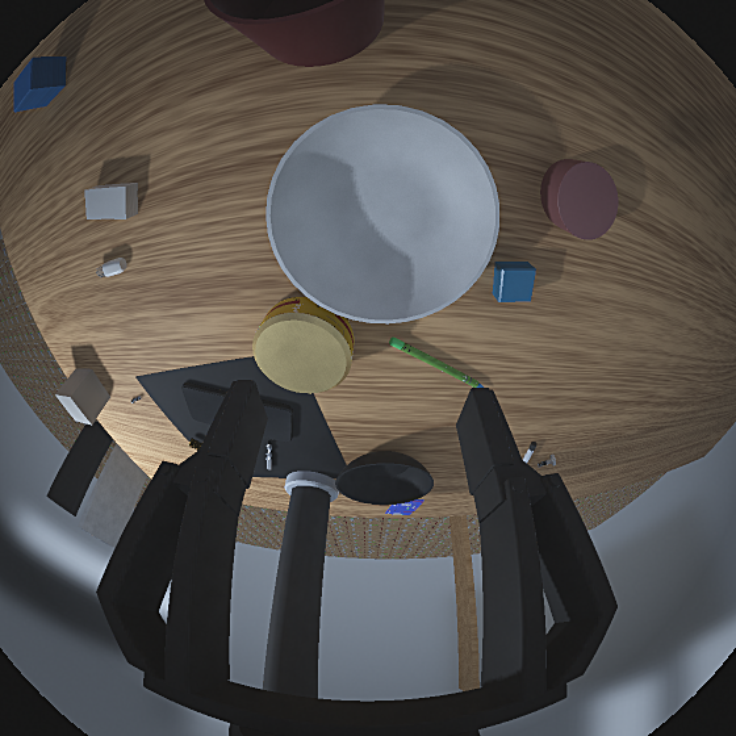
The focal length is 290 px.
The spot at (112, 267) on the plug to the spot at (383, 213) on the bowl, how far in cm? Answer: about 25.9 cm
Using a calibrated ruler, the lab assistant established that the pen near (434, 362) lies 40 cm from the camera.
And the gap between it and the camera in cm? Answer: 40 cm
